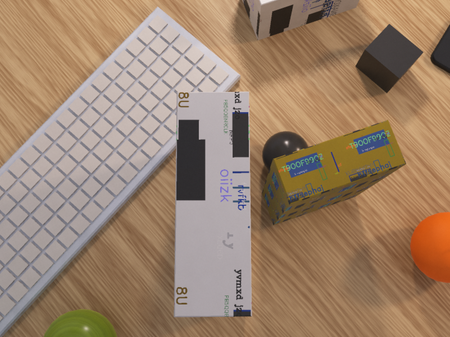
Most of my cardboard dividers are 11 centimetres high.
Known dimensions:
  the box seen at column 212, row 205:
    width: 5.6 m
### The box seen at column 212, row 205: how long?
~17.1 centimetres

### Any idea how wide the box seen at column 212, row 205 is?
5.6 m can't be right. It looks like about 5.6 centimetres.

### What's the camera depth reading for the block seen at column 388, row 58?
~56.9 centimetres

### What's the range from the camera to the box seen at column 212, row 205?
~39.3 centimetres

